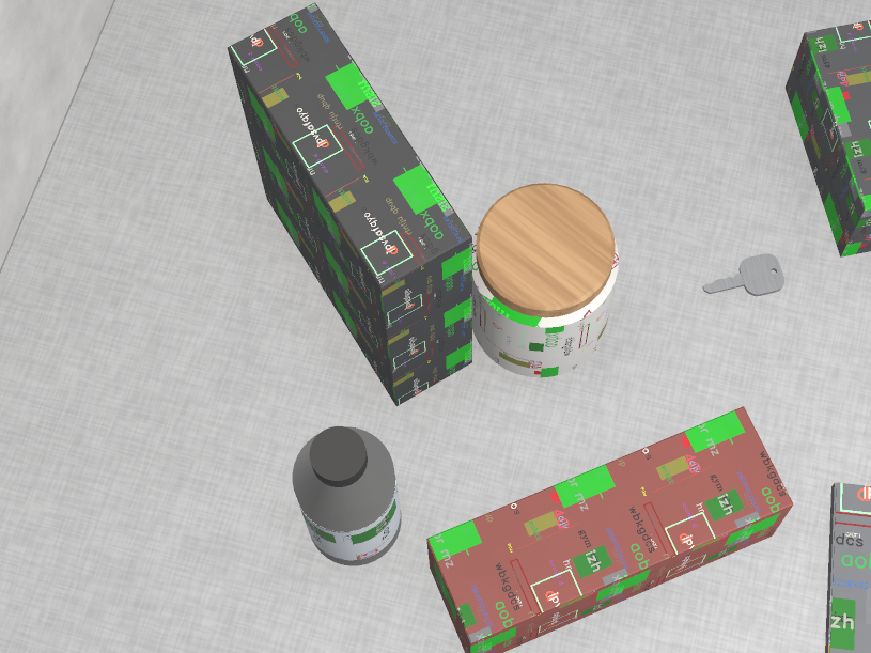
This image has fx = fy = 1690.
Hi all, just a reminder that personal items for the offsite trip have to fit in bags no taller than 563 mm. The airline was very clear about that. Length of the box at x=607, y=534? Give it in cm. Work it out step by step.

Depth ≈ 95.3 cm
Opposite edges: (445, 604), (772, 463)
Span in the image = √((772 − 445)² + (604 − 463)²) = 356 px
True span = depth × span in the image / focal length = 95.3 × 356 / 1690 = 20.1 cm
